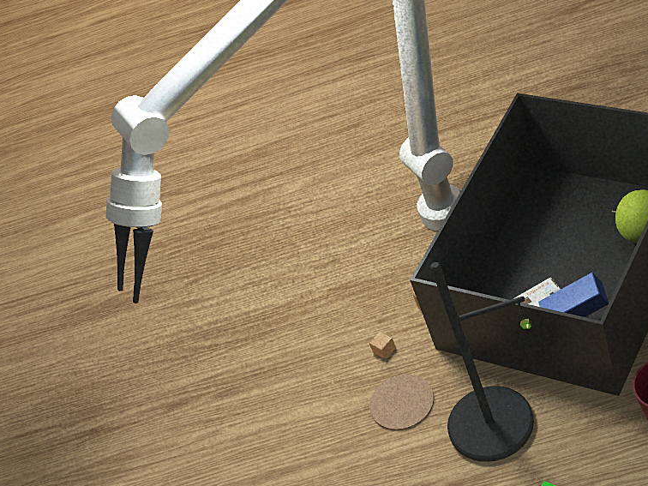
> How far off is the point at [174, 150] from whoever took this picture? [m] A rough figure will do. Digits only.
2.7
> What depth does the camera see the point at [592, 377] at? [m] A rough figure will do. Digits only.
2
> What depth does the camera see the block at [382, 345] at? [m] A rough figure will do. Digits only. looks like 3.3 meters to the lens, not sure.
2.2
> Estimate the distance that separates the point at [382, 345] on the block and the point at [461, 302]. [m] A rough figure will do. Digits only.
0.2
